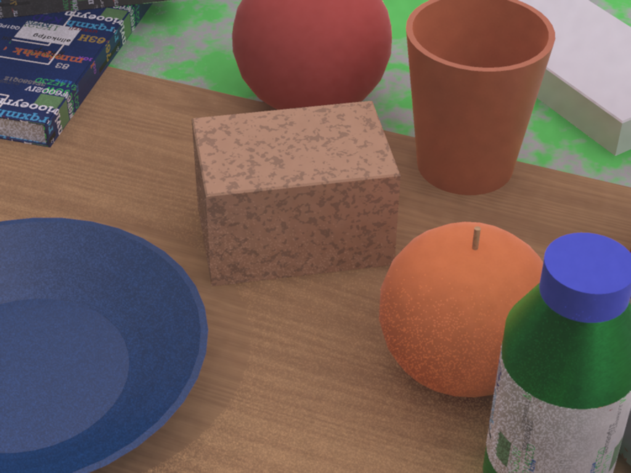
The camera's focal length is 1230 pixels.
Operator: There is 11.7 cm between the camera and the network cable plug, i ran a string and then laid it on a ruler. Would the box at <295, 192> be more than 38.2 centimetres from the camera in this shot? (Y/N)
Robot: Y.
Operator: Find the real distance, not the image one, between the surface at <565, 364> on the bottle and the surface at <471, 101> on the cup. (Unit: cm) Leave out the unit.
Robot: 18.5
